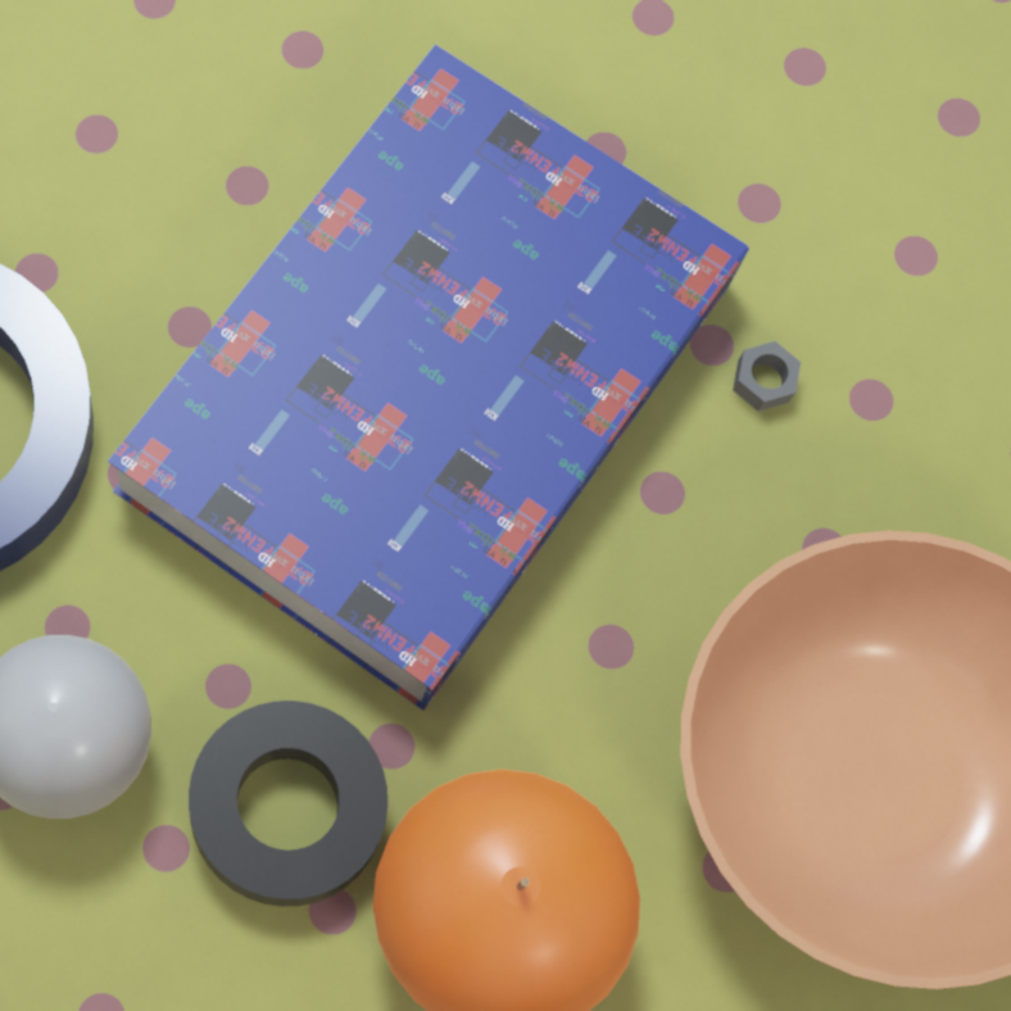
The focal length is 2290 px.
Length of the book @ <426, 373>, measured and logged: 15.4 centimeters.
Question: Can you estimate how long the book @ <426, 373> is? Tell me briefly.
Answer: 15.4 centimeters, going by the figure you gave.

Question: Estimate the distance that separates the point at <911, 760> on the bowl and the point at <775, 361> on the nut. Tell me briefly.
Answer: I get 11.5 centimeters.

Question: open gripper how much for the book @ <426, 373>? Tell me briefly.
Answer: 10.5 centimeters wide.

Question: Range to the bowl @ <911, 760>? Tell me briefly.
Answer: The camera is 60.3 centimeters from the bowl @ <911, 760>.

